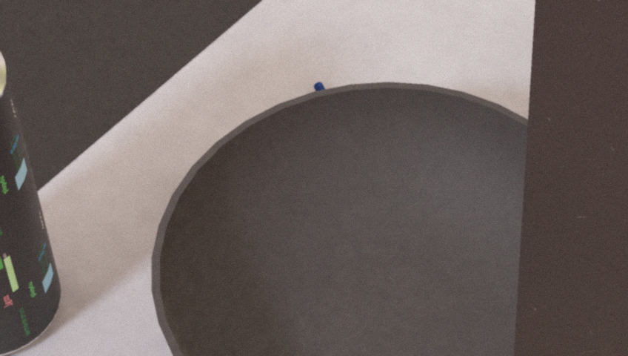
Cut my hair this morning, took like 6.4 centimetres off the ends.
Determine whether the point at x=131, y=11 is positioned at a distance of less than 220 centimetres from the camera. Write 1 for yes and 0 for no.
1
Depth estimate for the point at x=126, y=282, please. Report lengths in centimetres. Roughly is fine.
76 centimetres
